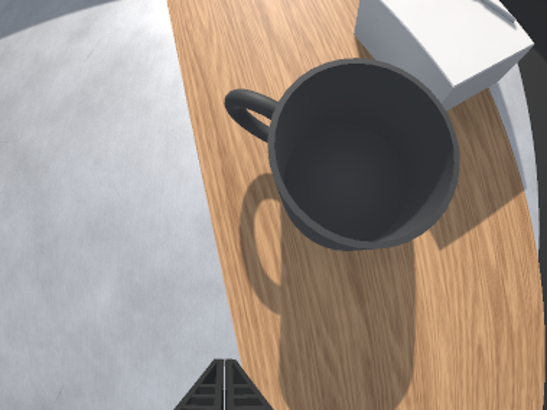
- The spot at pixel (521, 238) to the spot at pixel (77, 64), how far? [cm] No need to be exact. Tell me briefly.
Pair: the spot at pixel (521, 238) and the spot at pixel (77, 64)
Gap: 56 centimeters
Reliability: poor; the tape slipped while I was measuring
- About 40 centimeters.
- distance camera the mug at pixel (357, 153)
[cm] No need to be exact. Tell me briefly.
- The camera is 22 centimeters from the mug at pixel (357, 153).
